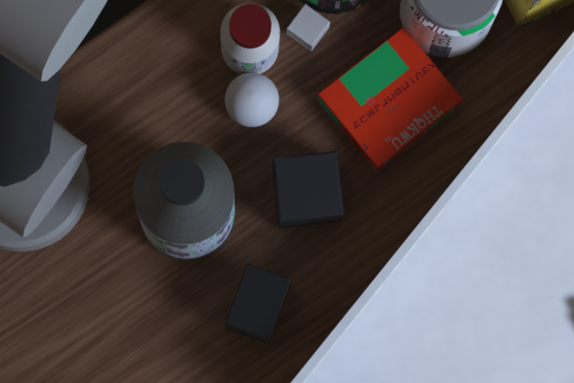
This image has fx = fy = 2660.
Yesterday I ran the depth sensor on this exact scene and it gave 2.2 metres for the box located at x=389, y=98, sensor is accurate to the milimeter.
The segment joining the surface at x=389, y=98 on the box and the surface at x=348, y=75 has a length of 0.04 metres.
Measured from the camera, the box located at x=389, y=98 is 2.2 metres away.
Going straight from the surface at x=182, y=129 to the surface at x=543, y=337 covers 0.35 metres.
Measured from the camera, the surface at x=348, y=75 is 2.2 metres away.
